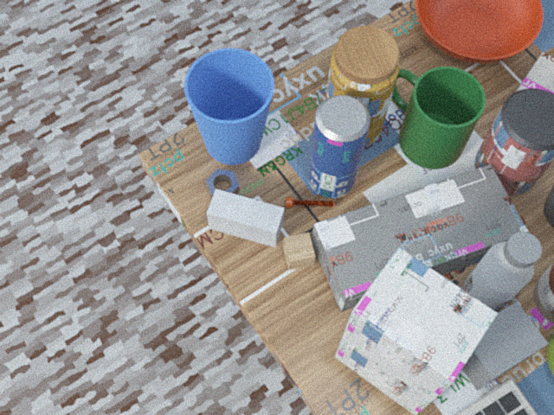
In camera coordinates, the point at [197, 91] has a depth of 31 inches.
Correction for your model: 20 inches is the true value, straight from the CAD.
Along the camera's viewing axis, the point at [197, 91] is 20 inches out.
